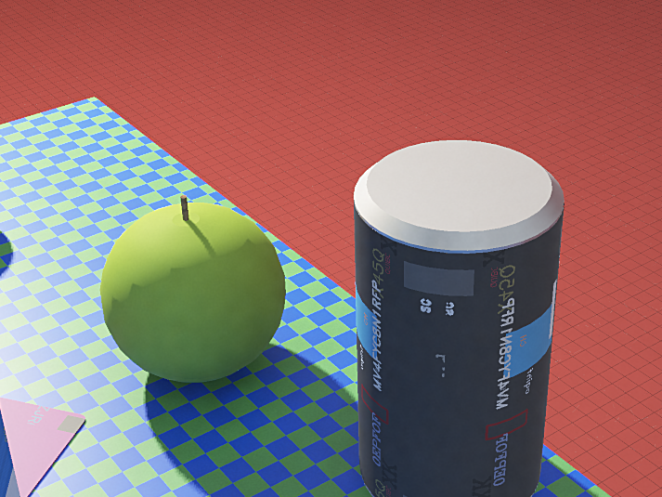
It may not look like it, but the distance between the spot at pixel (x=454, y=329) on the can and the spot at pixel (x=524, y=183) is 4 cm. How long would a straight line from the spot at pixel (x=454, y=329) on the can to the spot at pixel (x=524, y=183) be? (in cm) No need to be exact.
4 cm
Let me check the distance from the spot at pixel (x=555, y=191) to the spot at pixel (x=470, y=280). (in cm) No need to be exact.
3 cm
